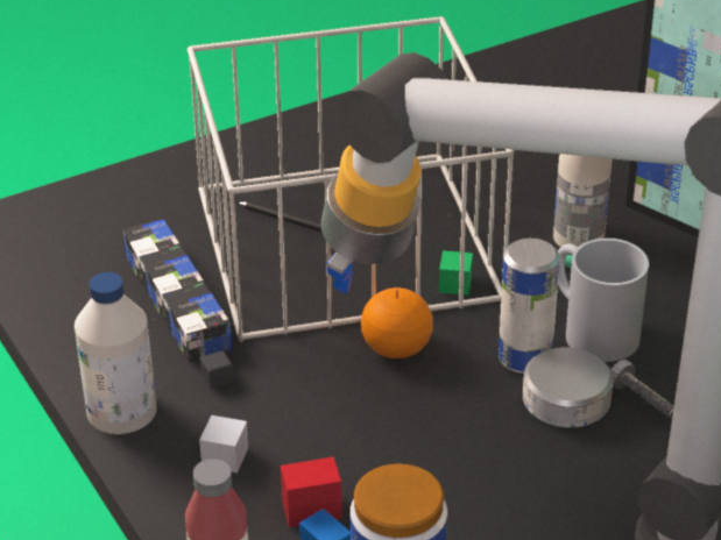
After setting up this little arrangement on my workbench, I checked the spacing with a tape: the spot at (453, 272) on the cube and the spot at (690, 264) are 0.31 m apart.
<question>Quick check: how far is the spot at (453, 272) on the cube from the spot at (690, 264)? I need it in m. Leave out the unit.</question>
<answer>0.31</answer>
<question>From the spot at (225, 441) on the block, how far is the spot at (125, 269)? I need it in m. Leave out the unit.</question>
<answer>0.39</answer>
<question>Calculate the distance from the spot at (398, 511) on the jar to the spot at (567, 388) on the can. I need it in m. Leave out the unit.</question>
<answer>0.39</answer>
